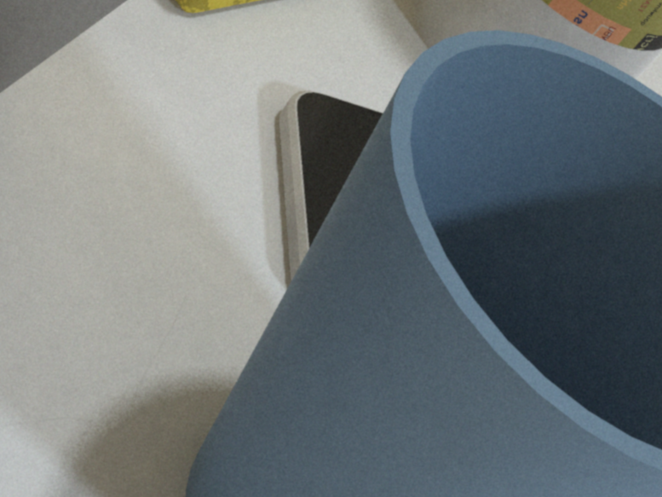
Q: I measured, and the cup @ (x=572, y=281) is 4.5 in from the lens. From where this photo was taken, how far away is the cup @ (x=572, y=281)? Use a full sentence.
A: The cup @ (x=572, y=281) is at a depth of 4.5 in.
